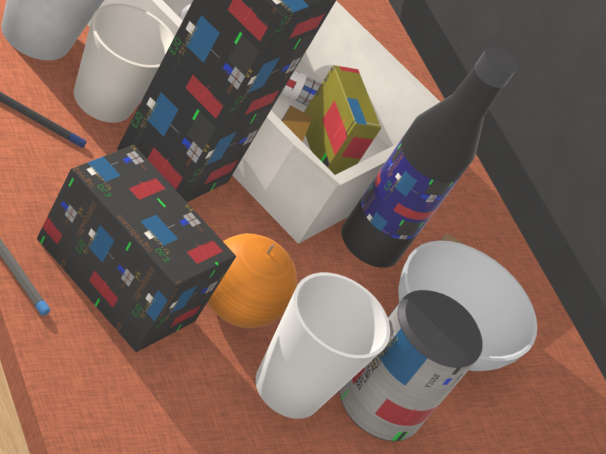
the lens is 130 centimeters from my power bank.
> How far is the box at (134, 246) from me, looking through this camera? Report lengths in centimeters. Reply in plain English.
Around 111.7 centimeters.
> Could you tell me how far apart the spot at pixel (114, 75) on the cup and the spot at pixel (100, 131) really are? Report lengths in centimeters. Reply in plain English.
5.9 centimeters or so.
